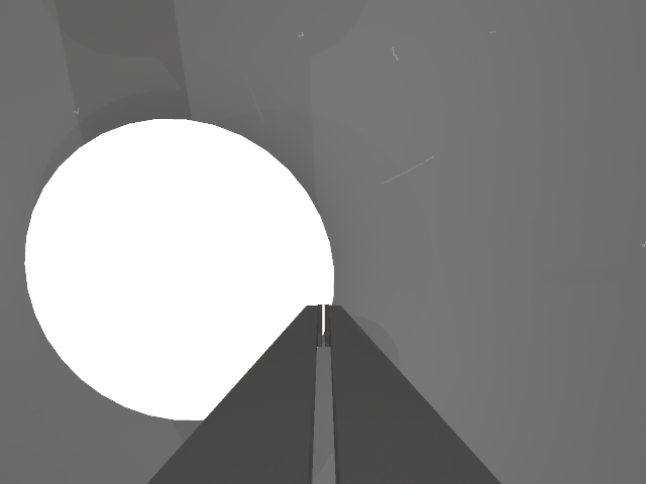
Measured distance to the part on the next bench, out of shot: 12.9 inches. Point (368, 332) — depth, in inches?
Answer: 7.8 inches
